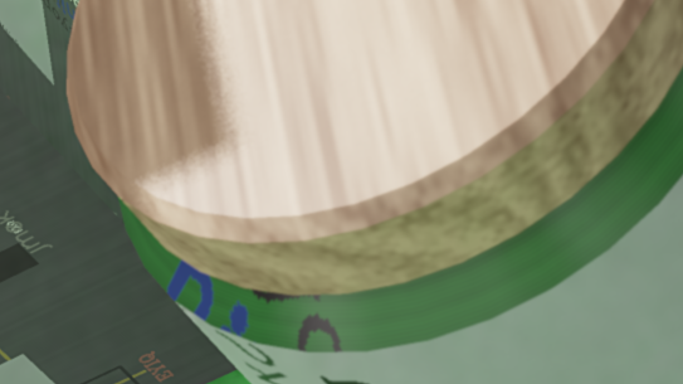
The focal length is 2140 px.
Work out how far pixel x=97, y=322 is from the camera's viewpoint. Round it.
Maybe 35 cm.

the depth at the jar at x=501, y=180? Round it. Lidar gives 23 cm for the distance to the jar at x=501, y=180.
From what you told me, 23 cm.

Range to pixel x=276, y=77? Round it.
It's 25 cm away.

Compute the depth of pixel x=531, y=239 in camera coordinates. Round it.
24 cm from the camera.

